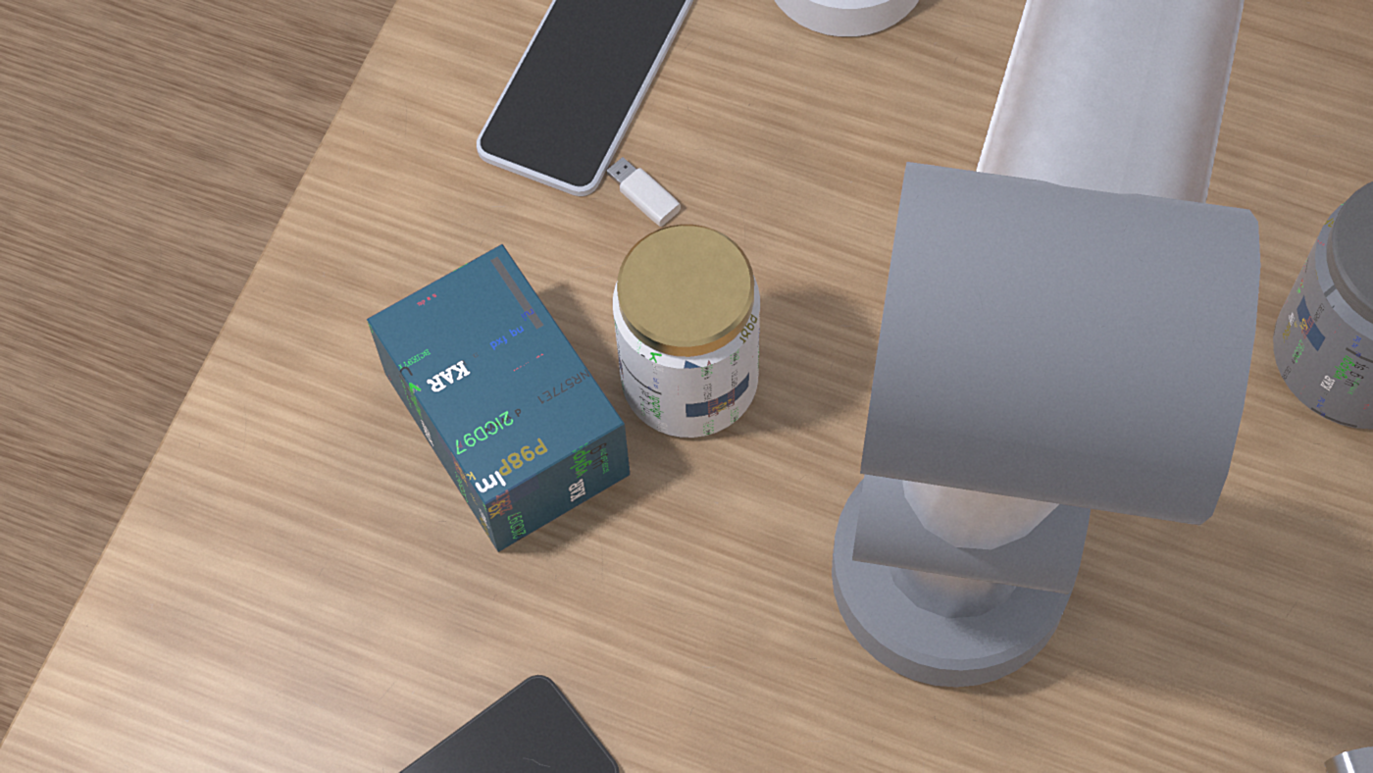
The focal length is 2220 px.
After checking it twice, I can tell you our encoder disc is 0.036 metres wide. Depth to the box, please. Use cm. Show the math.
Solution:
Real size ≈ 8.6 cm
Opposite edges: (427, 441), (573, 349)
Size in the image = √((573 − 427)² + (441 − 349)²) = 173 px
Distance = focal length × real size / size in the image = 2220 × 8.6 / 173 = 110.4 cm
